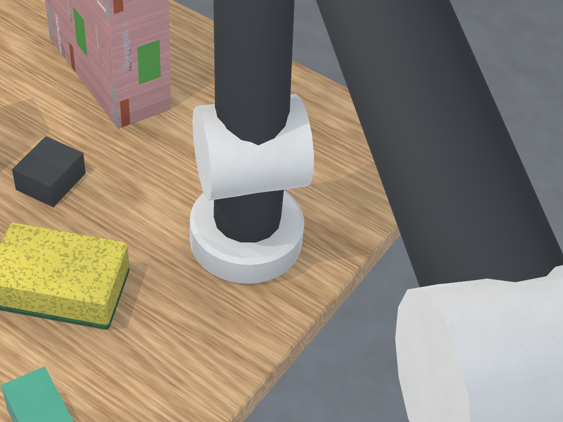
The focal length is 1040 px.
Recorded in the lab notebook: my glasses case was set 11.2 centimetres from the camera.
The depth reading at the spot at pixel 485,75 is 225.1 centimetres.
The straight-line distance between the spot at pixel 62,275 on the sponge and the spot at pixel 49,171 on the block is 13.4 centimetres.
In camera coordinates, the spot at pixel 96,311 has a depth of 87.1 centimetres.
